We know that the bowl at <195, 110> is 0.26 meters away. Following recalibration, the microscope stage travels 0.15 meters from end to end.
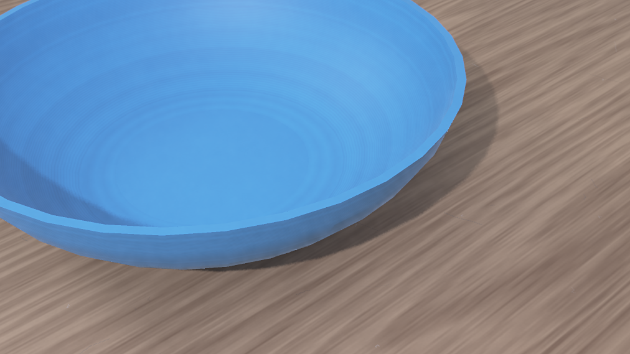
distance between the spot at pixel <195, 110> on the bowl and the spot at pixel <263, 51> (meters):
0.034
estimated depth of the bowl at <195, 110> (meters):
0.26
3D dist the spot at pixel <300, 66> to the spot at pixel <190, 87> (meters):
0.04
